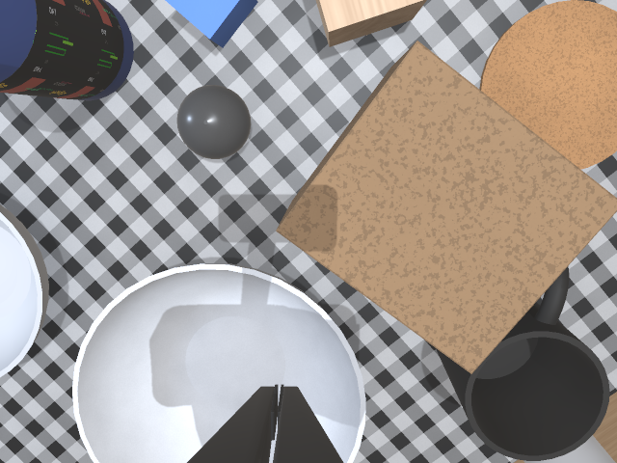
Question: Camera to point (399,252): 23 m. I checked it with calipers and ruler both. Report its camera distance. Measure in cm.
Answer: I think there's been a mix-up: it looks like 22.7 cm, not 23 m.

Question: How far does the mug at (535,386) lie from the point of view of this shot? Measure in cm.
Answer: 30.9 cm

